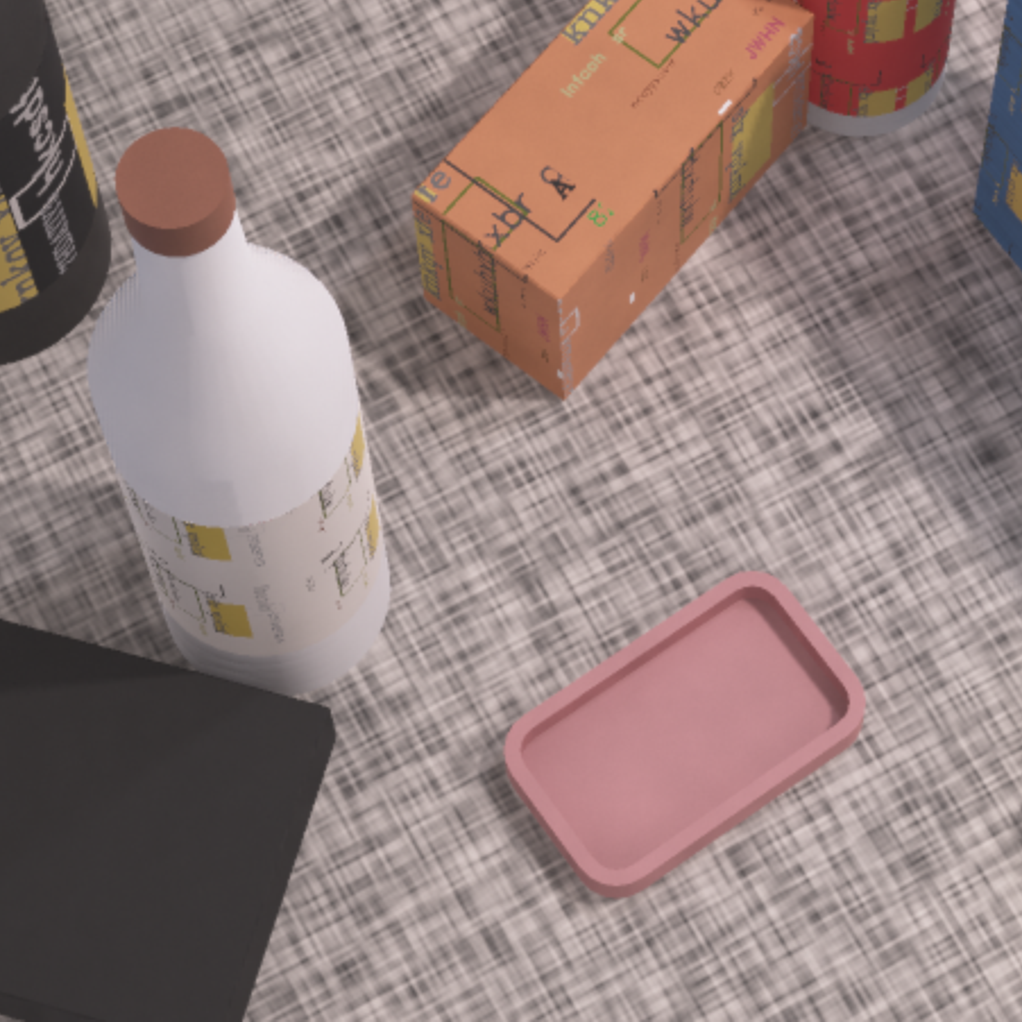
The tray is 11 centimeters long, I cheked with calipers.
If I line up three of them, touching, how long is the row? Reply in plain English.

That comes to 33 centimeters.

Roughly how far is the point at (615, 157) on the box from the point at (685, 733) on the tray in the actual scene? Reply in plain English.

The Euclidean distance from the point at (615, 157) on the box to the point at (685, 733) on the tray measures 19 centimeters.

